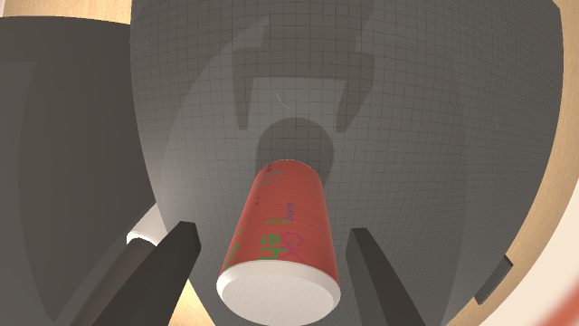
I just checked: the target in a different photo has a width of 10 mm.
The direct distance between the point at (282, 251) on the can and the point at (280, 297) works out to 26 mm.
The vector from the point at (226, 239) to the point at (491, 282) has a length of 1482 mm.
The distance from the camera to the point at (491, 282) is 715 mm.
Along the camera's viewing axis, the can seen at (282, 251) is 90 mm out.
